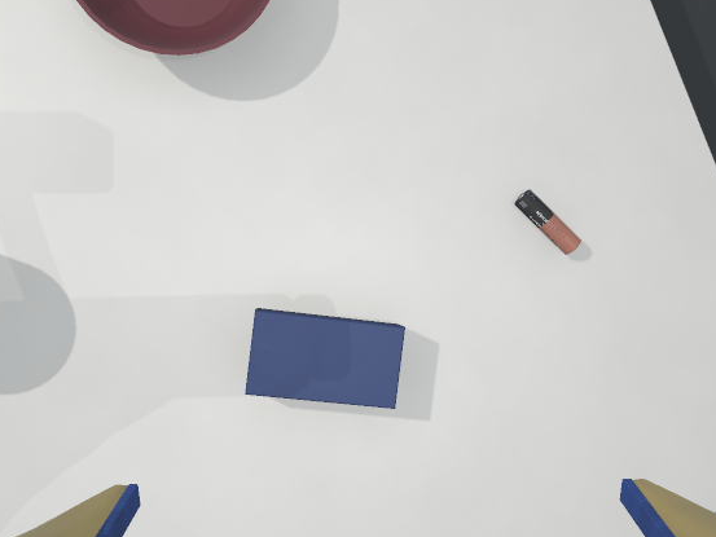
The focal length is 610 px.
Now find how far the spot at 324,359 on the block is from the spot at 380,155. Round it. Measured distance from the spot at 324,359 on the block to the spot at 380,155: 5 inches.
5 inches
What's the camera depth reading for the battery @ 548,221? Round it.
14 inches
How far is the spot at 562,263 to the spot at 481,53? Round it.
5 inches
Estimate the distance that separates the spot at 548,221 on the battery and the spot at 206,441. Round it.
10 inches
